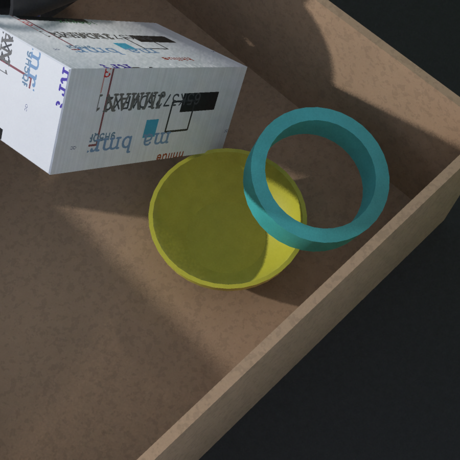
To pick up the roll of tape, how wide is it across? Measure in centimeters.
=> ~9.4 cm
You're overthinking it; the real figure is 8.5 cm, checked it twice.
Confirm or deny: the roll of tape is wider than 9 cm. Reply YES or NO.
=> NO
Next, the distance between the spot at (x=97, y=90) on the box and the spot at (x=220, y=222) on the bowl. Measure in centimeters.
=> ~14.5 cm
